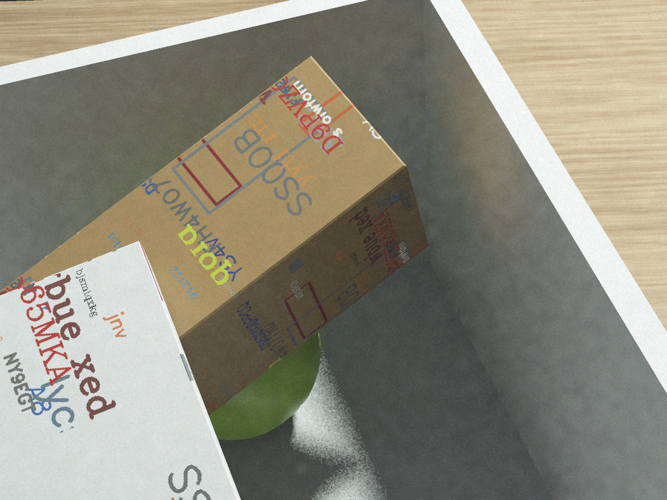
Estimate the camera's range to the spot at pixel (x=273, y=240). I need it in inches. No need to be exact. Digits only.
32
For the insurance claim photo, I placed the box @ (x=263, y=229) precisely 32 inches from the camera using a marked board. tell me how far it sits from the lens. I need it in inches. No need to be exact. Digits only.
32
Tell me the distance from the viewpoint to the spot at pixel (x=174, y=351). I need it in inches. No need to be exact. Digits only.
30
